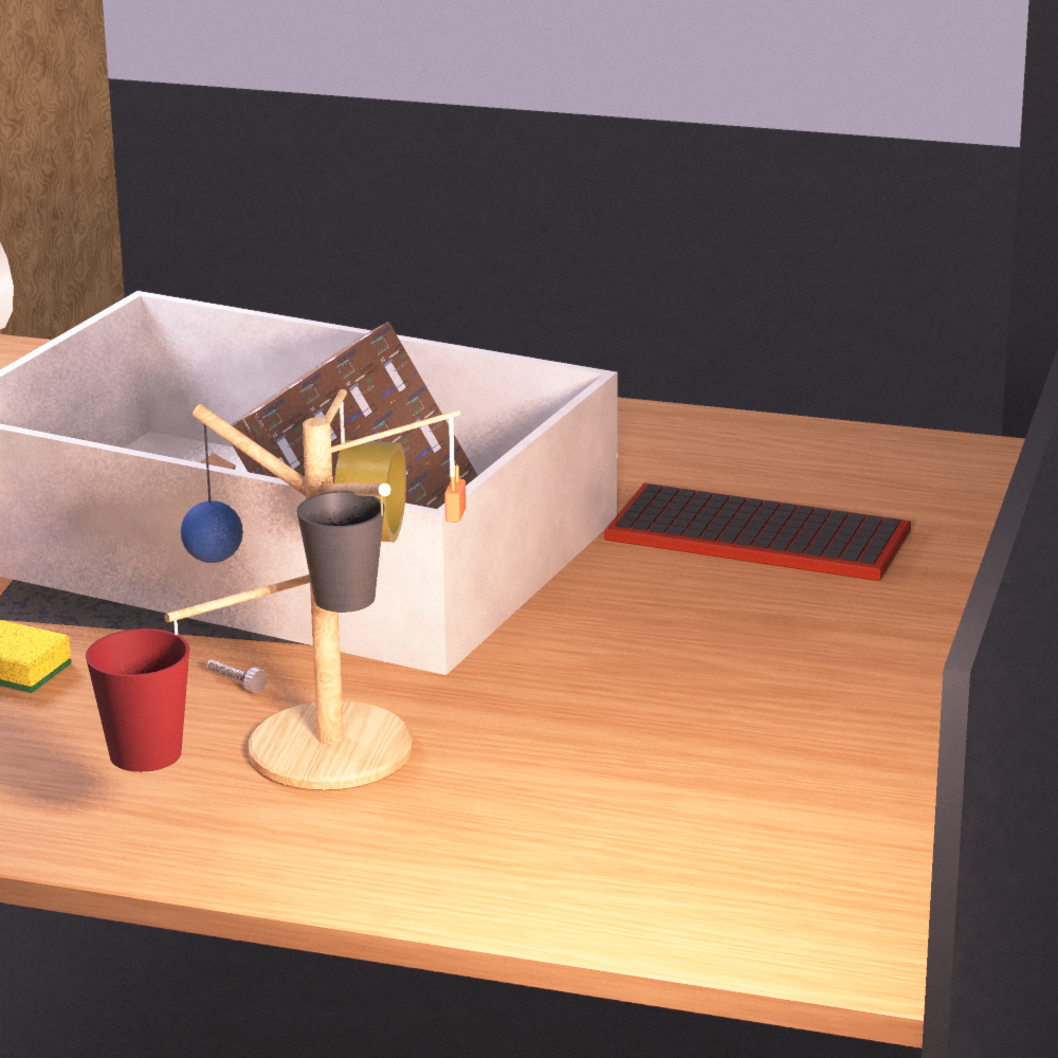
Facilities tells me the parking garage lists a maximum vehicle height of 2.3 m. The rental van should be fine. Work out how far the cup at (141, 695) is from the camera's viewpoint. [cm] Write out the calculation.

Real span ≈ 7.4 cm
Edges: (96, 700), (184, 700)
Span in the image = 184 − 96 = 88 px
Focal length ≈ 2900 px
Distance = focal length × real span ÷ span in the image = 2900 × 7.4 ÷ 88 = 243.9 cm
